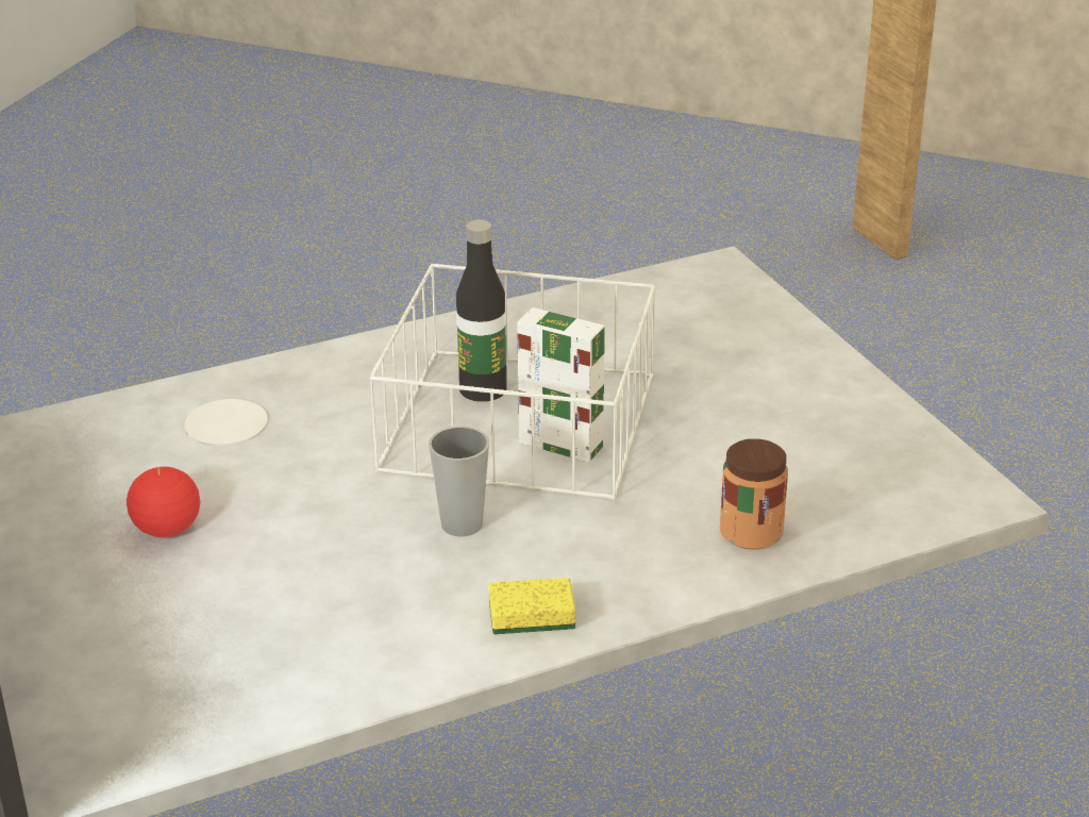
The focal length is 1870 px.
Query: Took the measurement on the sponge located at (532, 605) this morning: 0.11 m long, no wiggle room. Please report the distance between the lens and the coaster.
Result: around 2.91 m
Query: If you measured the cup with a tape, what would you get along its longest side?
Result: around 0.15 m
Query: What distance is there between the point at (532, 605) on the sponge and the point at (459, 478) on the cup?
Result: around 0.23 m
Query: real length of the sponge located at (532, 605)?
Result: 0.11 m
